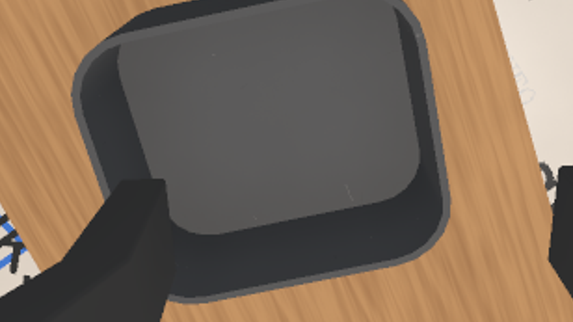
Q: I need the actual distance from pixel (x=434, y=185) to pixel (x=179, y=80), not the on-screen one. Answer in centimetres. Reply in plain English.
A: 12.4 cm or so.
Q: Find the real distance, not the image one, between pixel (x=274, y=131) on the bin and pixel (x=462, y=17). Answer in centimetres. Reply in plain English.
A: Roughly 10.2 cm.
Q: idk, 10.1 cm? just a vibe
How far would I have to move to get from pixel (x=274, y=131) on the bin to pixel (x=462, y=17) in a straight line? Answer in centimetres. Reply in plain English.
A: That's roughly 10.2 cm.
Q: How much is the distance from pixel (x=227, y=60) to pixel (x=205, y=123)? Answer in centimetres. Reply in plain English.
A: 3.3 cm or so.
